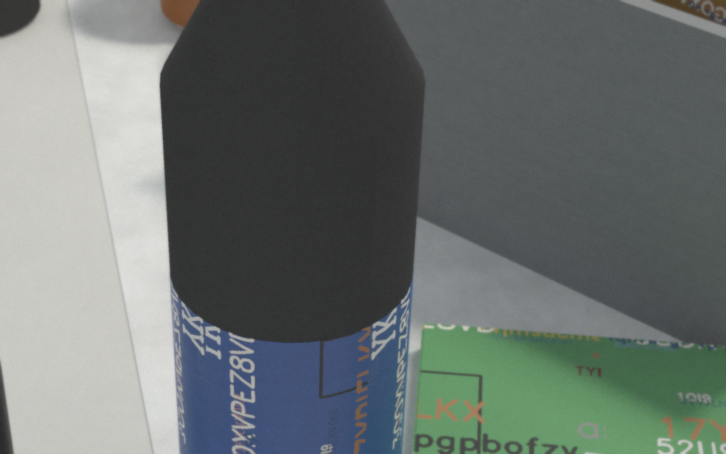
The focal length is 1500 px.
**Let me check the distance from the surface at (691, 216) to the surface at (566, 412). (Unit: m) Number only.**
0.115

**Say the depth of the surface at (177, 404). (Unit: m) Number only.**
0.566

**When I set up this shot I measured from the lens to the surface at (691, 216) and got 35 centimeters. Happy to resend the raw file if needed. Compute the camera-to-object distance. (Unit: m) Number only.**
0.35

